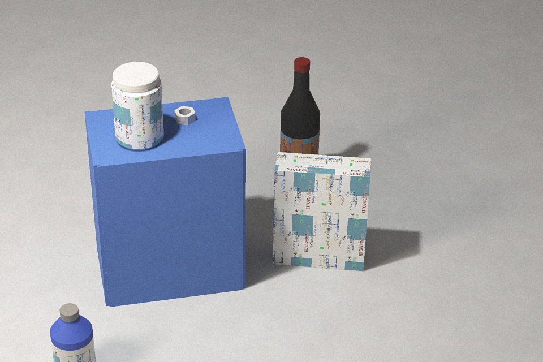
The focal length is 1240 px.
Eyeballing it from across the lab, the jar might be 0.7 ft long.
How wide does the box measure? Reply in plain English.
Edge to edge, the box spans 0.5 ft.
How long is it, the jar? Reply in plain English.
The true length of the jar, not its pixel size, is 0.5 ft.
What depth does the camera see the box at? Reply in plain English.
The distance from the camera to the box is 7.3 ft.
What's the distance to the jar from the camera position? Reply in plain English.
The jar is at a depth of 6.6 ft.
